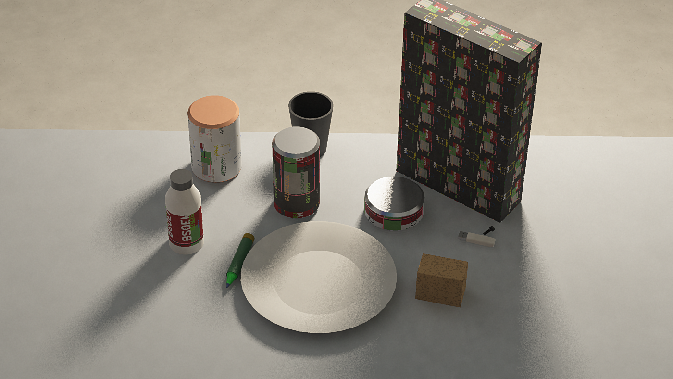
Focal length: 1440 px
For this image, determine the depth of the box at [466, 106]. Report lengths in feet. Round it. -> About 6 ft.
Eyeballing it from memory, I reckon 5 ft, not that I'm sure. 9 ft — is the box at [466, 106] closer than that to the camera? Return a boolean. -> True
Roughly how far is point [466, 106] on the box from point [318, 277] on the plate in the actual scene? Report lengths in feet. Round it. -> About 1 ft.
